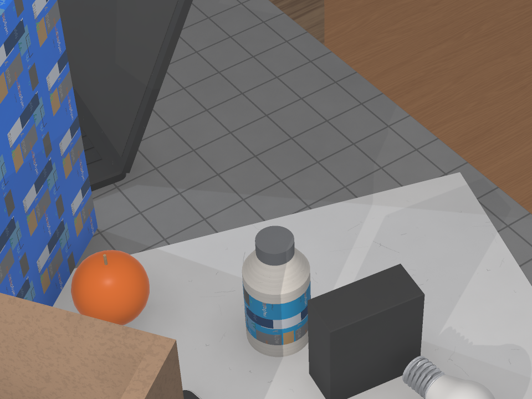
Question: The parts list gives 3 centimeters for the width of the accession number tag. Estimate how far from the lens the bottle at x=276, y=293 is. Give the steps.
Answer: Actual span ≈ 5.2 cm
Edge pixels: (243, 292), (310, 290)
Span in pixels = √((310 - 243)² + (292 - 290)²) = 67 px
Focal length ≈ 1320 px
Depth = focal length × actual span / span in pixels = 1320 × 5.2 / 67 = 102.4 cm
